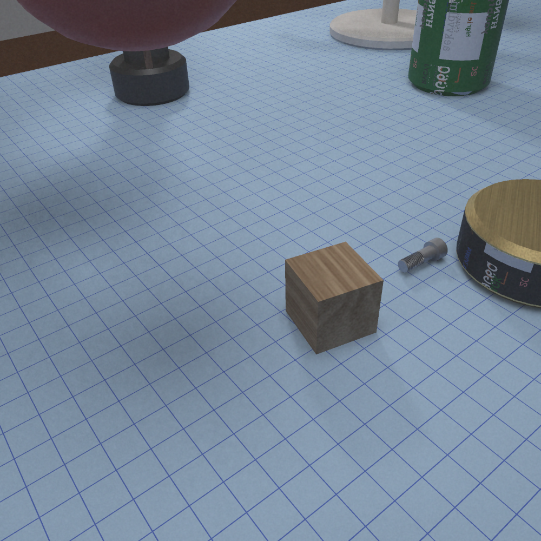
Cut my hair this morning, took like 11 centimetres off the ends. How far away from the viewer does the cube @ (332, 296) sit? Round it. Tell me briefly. Its depth is about 24 centimetres.
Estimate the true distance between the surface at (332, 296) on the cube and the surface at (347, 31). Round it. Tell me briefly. Roughly 52 centimetres in a straight line.
